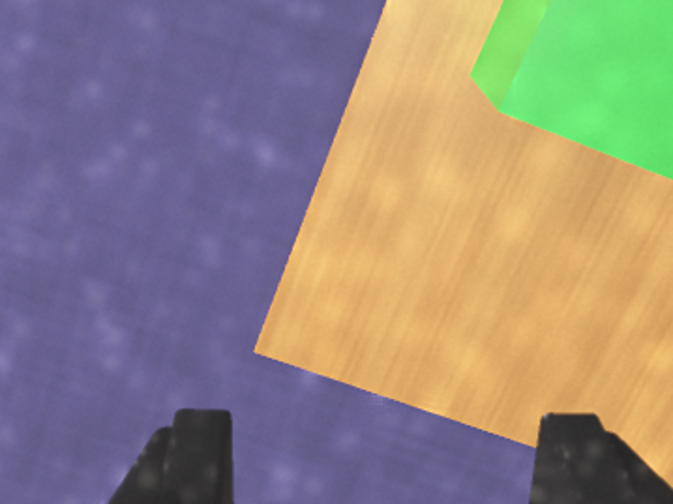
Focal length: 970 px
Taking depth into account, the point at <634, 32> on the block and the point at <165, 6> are 0.097 meters apart.
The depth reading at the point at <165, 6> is 0.211 meters.
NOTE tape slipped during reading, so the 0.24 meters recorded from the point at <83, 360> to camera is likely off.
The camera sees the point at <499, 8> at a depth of 0.21 meters.
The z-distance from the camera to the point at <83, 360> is 0.239 meters.
